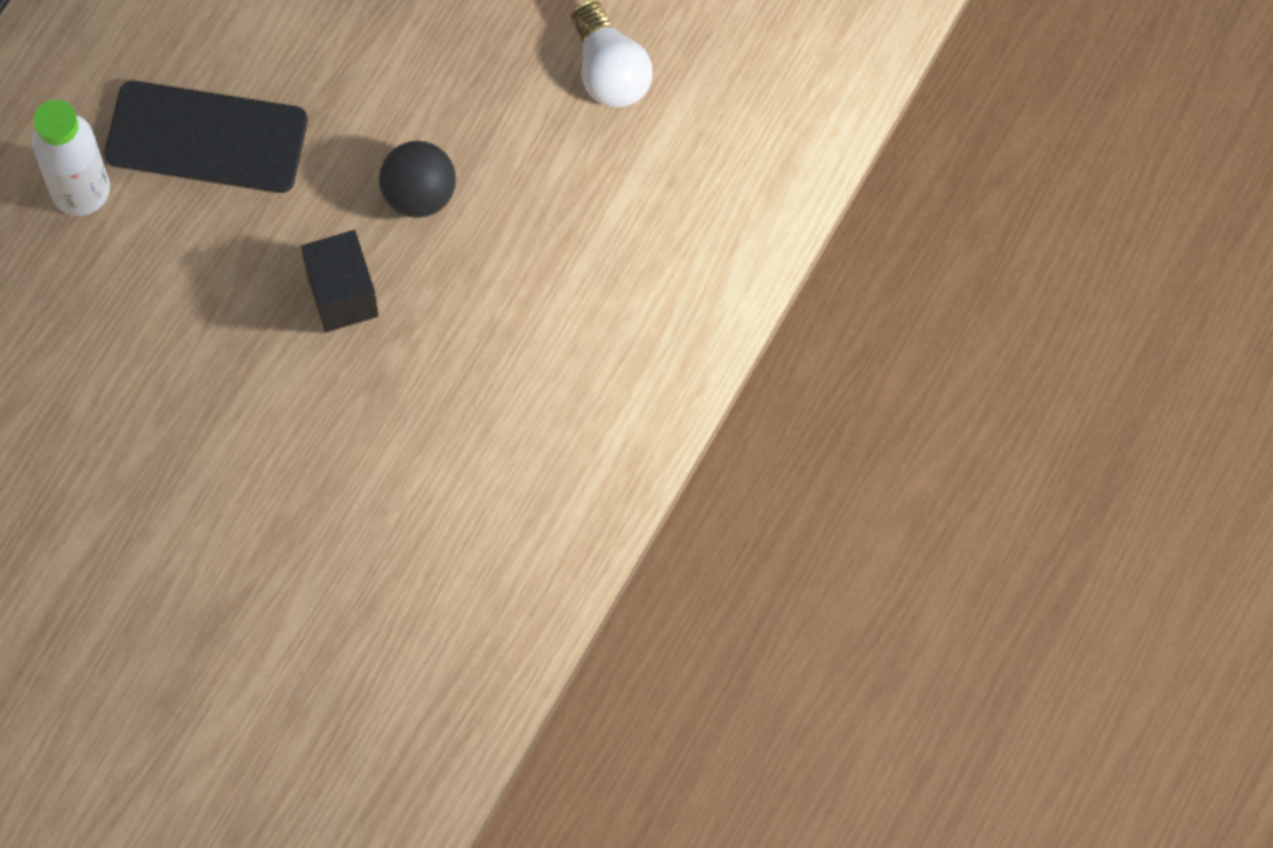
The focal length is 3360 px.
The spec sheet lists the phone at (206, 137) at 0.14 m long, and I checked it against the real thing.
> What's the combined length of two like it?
0.28 m
